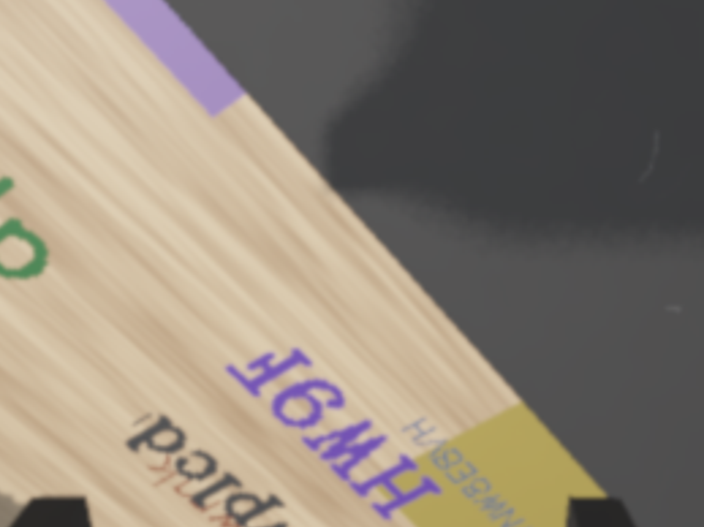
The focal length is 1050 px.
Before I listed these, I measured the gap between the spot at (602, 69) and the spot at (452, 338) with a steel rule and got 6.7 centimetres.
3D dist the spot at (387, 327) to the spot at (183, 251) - 4.5 centimetres
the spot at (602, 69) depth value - 18.7 centimetres
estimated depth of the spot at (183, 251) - 21.3 centimetres
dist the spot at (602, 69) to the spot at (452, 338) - 6.7 centimetres
